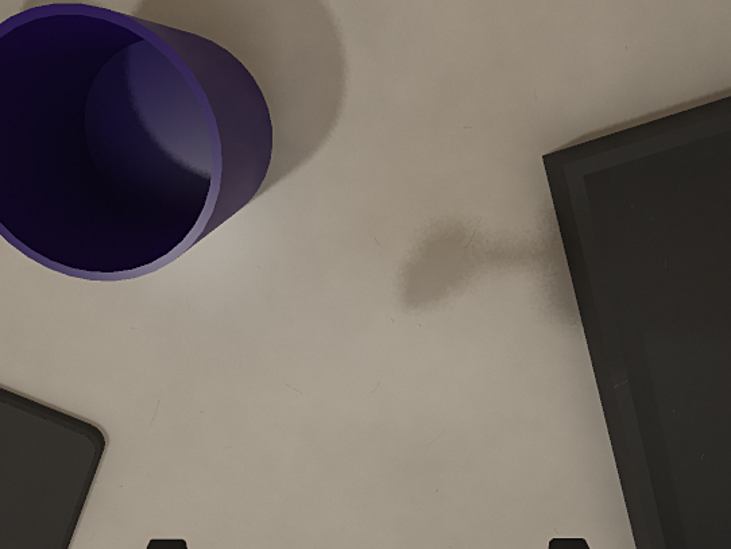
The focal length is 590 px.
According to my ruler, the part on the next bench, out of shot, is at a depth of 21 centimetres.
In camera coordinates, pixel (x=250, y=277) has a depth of 27 centimetres.
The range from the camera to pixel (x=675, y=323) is 27 centimetres.
